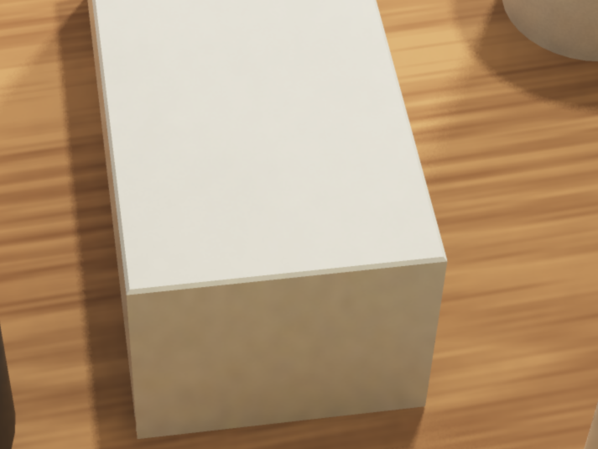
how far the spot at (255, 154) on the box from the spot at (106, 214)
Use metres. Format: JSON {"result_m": 0.075}
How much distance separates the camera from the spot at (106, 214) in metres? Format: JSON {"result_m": 0.448}
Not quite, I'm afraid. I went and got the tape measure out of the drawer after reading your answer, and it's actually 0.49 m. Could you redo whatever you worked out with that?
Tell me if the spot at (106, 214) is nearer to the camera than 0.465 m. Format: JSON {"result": false}
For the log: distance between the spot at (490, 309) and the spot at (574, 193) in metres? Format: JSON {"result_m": 0.051}
